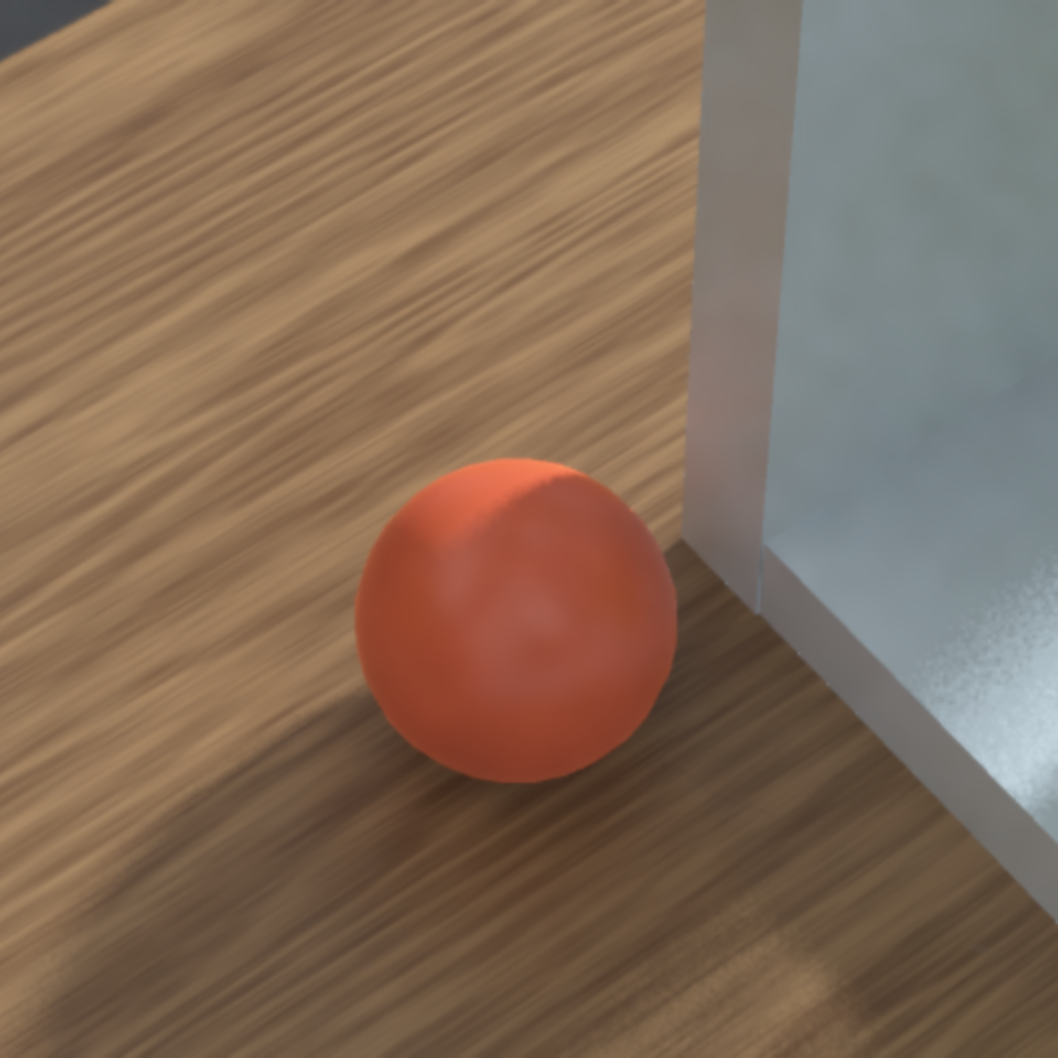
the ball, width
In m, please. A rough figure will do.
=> 0.04 meters.
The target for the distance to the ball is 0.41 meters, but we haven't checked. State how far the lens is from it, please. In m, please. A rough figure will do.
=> 0.44 meters.
